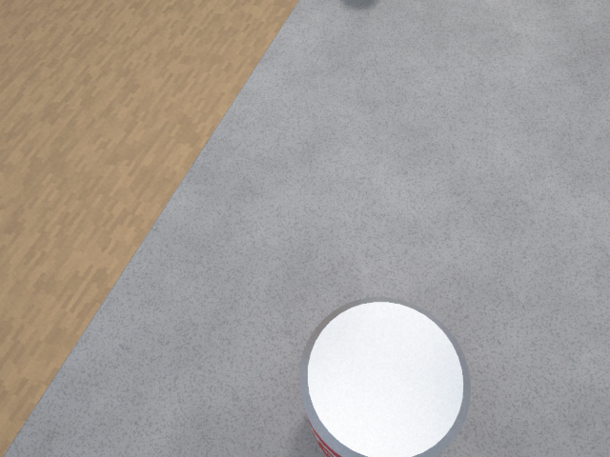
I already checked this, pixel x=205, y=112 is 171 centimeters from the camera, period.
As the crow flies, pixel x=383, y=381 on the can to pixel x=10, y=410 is 134 centimeters.
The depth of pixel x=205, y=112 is 171 centimeters.
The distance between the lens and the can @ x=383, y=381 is 26 centimeters.
